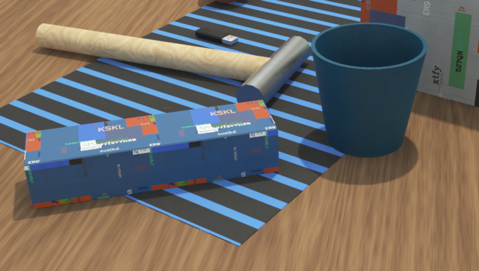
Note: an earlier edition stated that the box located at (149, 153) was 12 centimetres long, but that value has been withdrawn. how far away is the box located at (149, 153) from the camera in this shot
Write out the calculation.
Real span ≈ 18.2 cm
Edges: (25, 171), (277, 133)
Apparent span = sqrt((277 - 25)^2 + (171 - 133)^2) = 255 px
Focal length ≈ 780 px
Distance from the camera = focal length * real span / apparent span = 780 * 18.2 / 255 = 55.7 cm
